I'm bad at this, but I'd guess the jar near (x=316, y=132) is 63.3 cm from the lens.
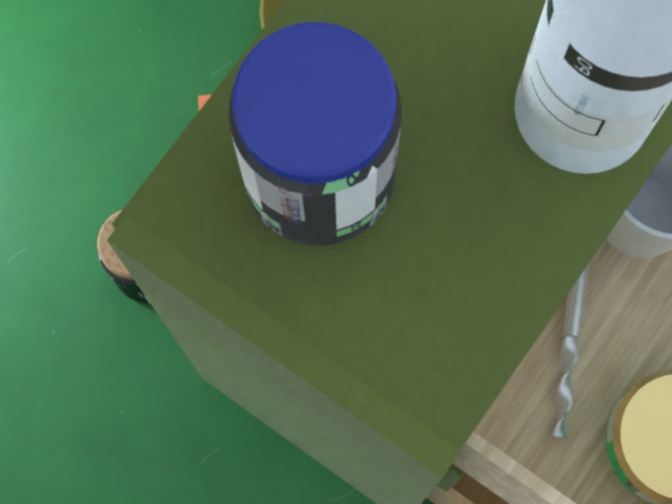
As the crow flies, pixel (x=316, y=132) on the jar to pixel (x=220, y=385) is 57.4 cm.
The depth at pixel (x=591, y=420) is 90.5 cm.
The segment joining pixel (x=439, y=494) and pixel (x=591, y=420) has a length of 25.5 cm.
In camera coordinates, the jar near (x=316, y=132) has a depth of 64.8 cm.
